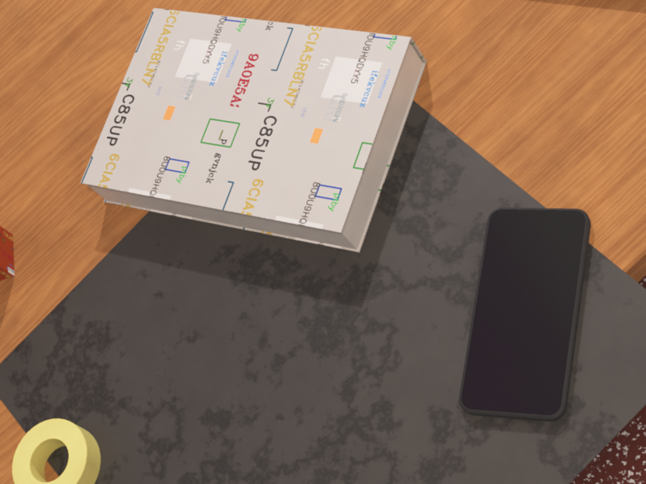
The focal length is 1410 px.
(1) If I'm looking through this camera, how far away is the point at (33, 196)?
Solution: around 1129 millimetres
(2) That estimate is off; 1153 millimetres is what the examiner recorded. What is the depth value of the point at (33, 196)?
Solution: 1153 millimetres
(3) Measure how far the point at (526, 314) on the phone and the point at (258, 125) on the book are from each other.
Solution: around 253 millimetres
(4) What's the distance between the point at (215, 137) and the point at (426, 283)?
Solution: around 201 millimetres
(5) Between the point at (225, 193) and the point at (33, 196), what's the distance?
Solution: around 203 millimetres
